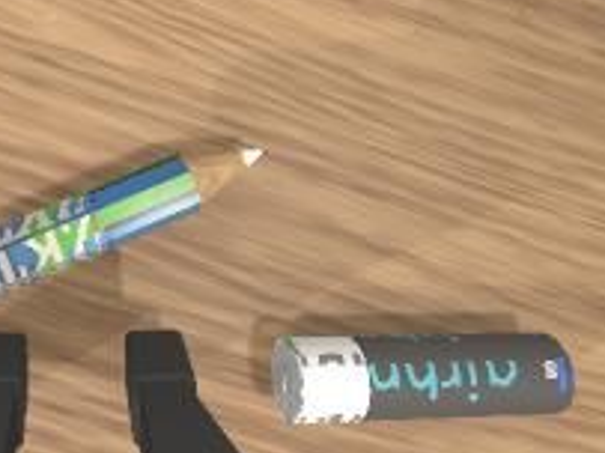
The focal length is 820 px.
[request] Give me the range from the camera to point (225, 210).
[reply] approximately 15 centimeters
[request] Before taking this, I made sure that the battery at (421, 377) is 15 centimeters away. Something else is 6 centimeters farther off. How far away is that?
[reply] 21 centimeters
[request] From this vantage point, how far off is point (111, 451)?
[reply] approximately 15 centimeters
